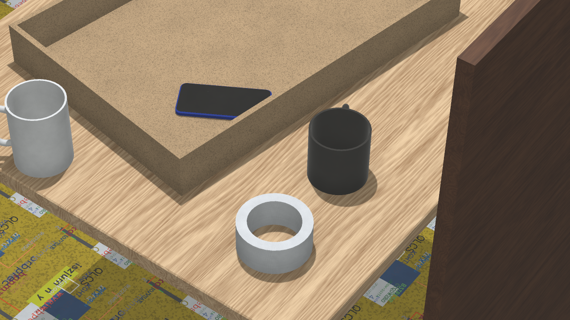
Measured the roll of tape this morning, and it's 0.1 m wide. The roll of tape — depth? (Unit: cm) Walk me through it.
Physical size: about 10.0 cm, as given
Edges: (235, 233), (313, 233)
Size in pixels = 313 - 235 = 78 px
Focal length: about 1440 px
Distance from the camera = focal length * physical size / size in pixels = 1440 * 10.0 / 78 = 184.6 cm
